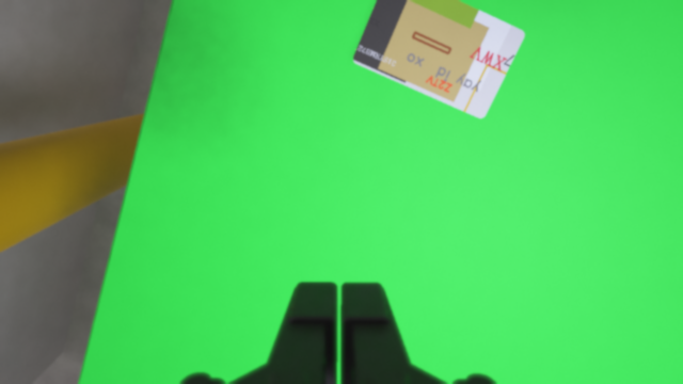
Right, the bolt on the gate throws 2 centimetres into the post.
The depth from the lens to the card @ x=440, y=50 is 27 centimetres.
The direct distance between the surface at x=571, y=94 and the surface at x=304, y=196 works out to 17.1 centimetres.
